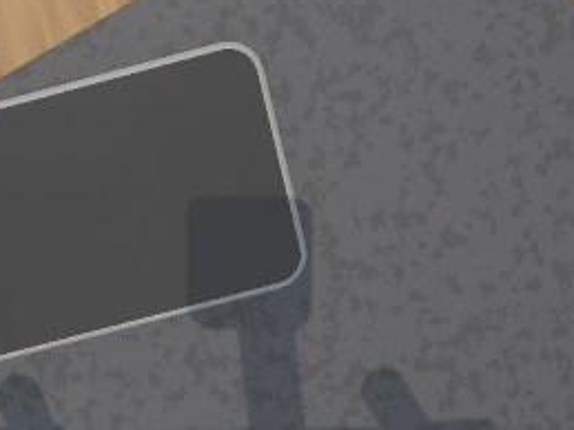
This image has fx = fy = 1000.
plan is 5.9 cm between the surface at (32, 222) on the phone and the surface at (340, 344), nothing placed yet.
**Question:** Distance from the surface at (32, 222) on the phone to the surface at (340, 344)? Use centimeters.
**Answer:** 10.4

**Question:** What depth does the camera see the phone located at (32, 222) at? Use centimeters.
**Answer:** 29.1

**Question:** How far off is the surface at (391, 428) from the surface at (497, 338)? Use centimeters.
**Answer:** 4.4

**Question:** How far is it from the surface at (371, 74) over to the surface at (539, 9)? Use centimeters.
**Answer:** 5.3

